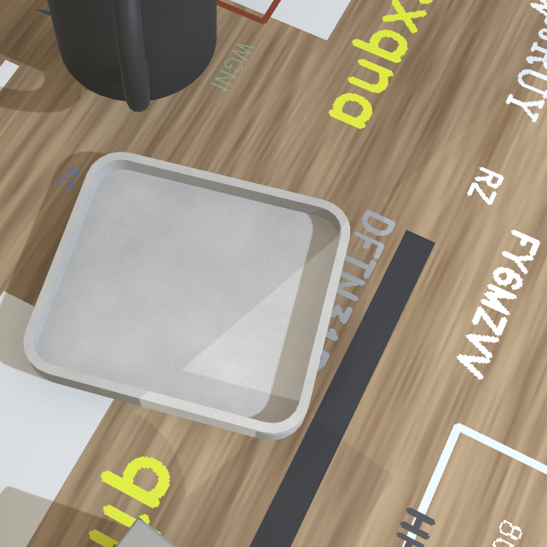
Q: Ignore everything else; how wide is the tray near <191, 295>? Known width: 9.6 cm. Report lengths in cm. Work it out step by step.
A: Actual size = 9.6 cm (from the question)
So the width is 9.6 cm.
